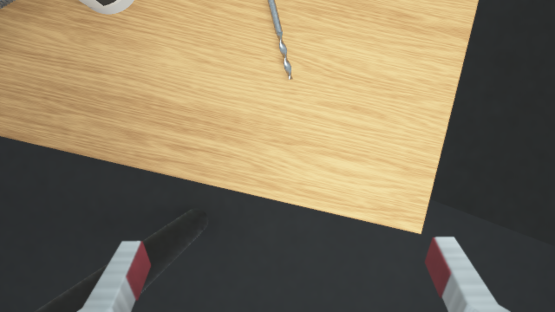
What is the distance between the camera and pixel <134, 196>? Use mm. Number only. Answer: 1249
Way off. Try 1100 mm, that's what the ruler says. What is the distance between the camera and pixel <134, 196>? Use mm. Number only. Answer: 1100
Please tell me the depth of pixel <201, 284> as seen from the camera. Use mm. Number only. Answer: 1102
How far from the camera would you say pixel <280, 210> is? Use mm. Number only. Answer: 1087
